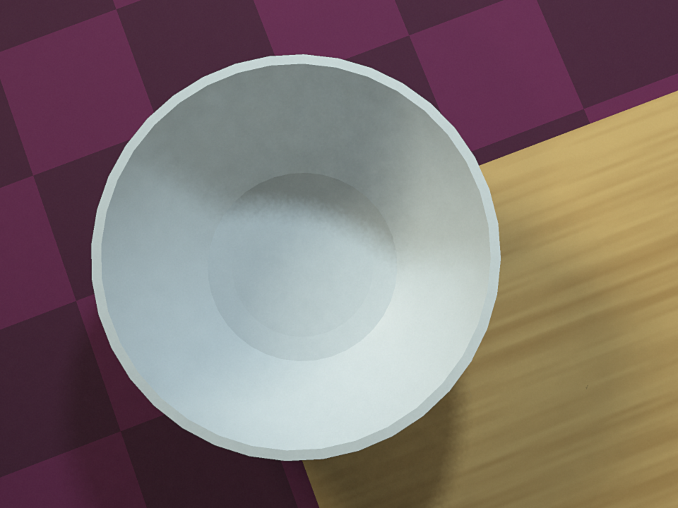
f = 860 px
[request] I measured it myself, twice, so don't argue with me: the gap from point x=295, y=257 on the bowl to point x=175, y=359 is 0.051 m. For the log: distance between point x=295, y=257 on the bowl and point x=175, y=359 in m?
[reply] It comes to 0.051 m.
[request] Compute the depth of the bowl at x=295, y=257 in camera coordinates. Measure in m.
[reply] The depth is 0.279 m.
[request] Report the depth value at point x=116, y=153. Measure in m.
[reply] It's 0.288 m away.
